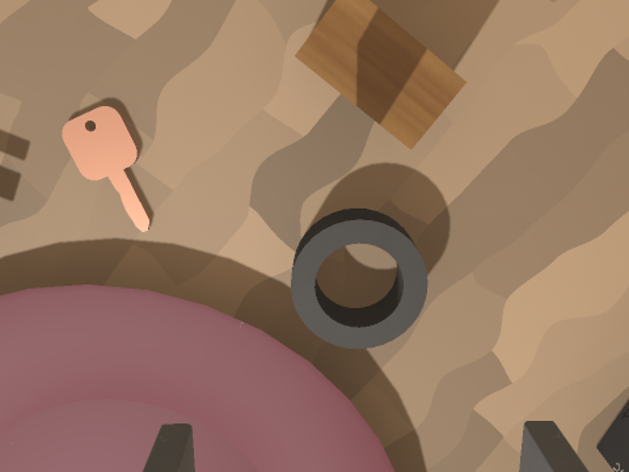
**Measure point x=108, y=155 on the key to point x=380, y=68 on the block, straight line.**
10.5 centimetres

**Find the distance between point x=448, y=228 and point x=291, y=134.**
7 centimetres

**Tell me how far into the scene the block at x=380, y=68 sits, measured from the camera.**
18.7 centimetres

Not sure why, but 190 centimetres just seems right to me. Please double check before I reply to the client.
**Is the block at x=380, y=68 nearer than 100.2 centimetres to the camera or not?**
Yep

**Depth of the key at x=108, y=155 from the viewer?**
22 centimetres

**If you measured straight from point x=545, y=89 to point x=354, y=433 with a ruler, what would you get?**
14.8 centimetres

